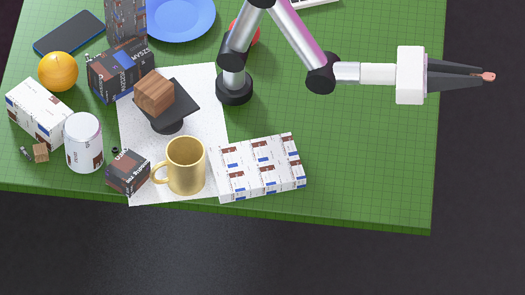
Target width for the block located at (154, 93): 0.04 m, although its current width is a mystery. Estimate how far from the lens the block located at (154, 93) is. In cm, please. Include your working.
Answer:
Real span ≈ 7.9 cm
Edges: (139, 106), (169, 80)
Span in pixels = √((169 - 139)² + (106 - 80)²) = 40 px
Focal length ≈ 1780 px
Distance from the camera = focal length × real span / span in pixels = 1780 × 7.9 / 40 = 351.6 cm
